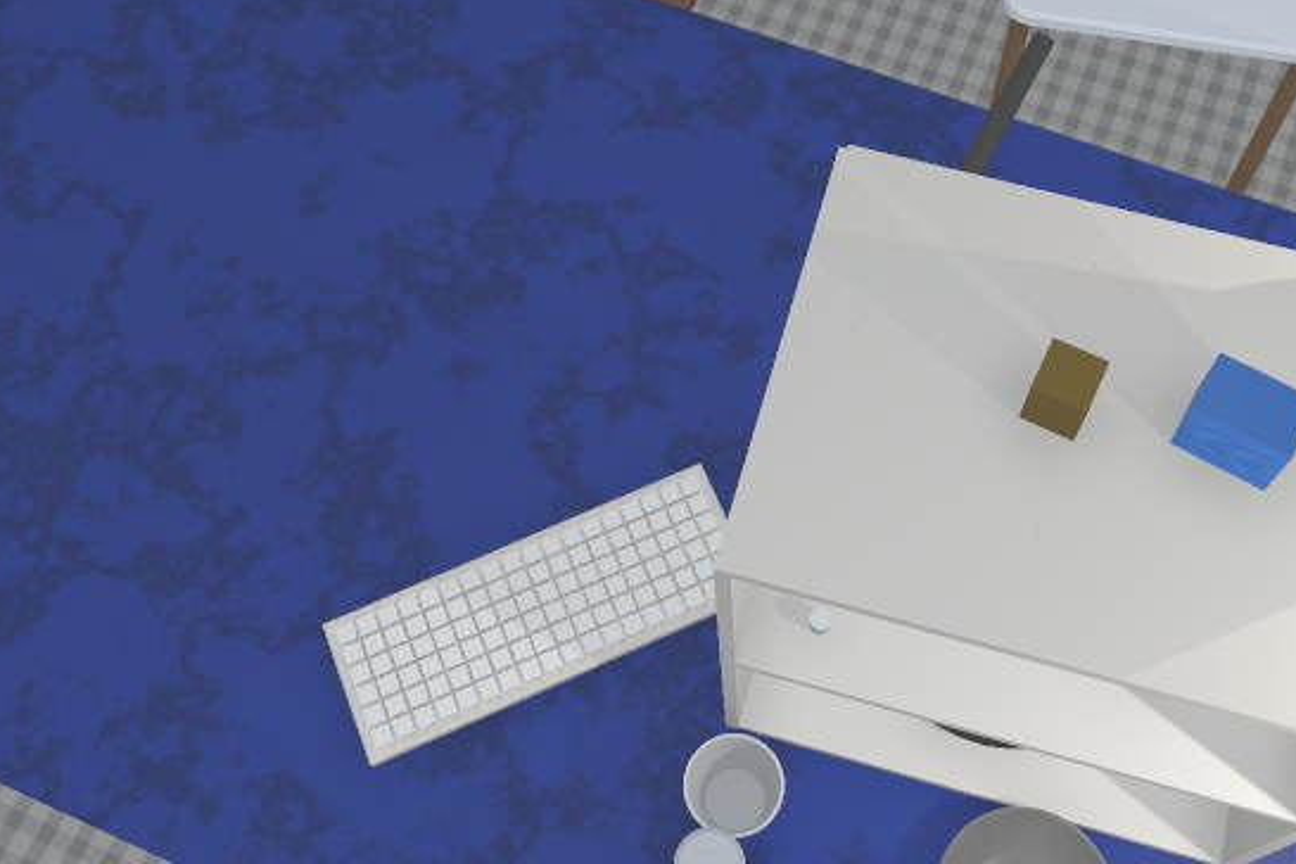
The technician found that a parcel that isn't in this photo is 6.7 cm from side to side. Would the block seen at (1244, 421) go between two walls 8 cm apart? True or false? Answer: true
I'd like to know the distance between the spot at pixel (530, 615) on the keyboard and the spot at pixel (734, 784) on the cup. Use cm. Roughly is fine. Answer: 23
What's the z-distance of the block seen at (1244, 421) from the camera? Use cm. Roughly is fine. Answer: 92
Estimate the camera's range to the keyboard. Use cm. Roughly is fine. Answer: 139
